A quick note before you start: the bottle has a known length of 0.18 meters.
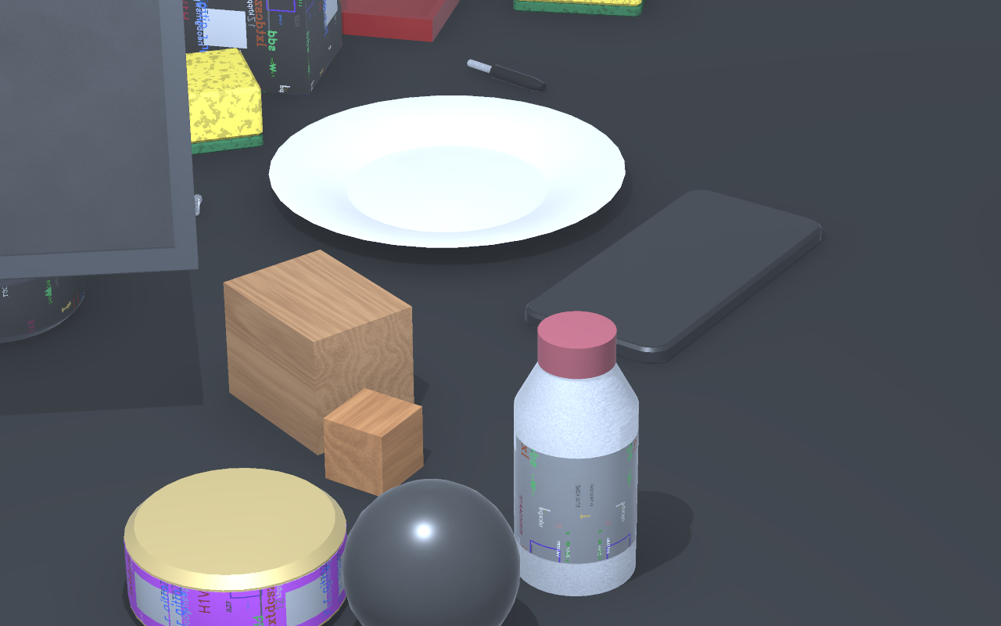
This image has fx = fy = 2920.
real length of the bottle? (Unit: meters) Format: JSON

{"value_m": 0.18}

